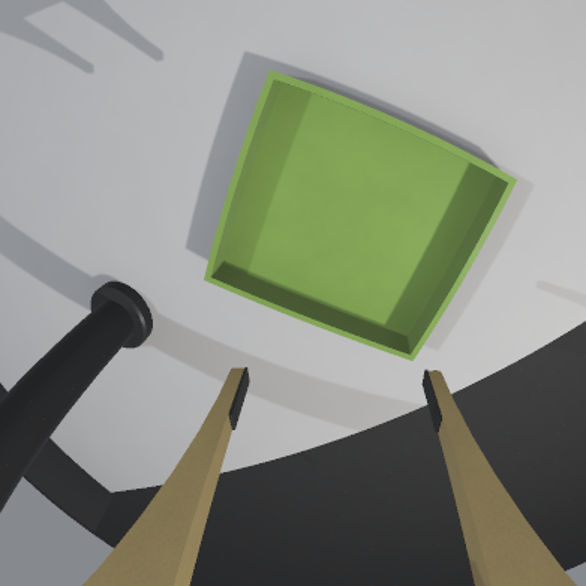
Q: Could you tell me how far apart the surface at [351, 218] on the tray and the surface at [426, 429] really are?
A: 129 centimeters
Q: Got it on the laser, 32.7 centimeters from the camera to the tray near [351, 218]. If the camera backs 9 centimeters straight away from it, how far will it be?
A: 41.7 centimeters
